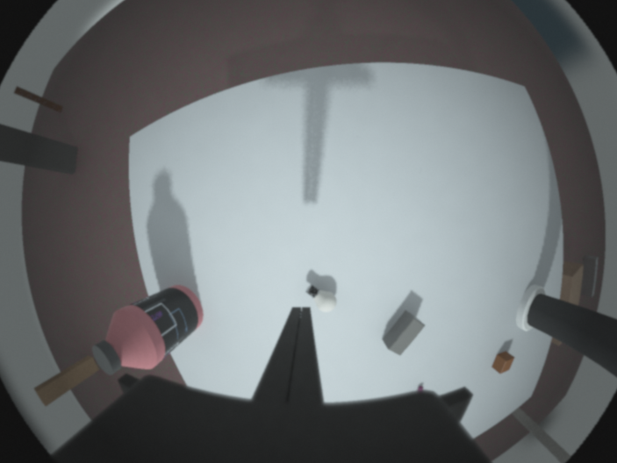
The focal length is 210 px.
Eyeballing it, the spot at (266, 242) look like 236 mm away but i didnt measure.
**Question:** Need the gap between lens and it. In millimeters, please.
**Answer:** The camera is 245 mm from the spot at (266, 242).

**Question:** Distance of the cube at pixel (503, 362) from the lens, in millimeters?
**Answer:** Roughly 217 mm.

